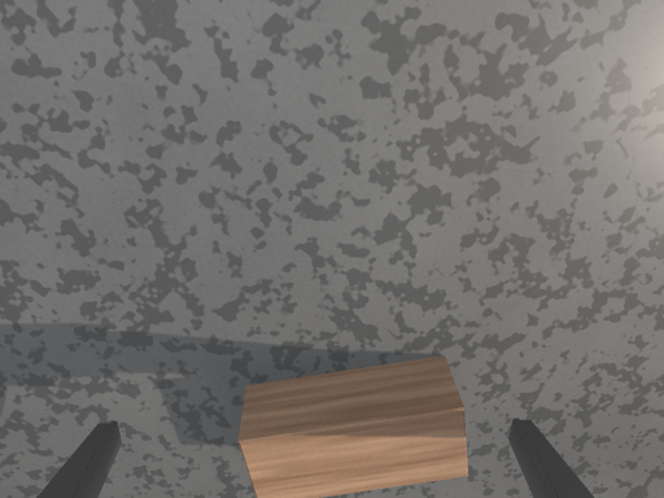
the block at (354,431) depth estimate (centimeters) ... 12.1
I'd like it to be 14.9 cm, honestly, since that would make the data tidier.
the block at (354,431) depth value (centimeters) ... 12.1
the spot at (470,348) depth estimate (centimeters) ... 13.7
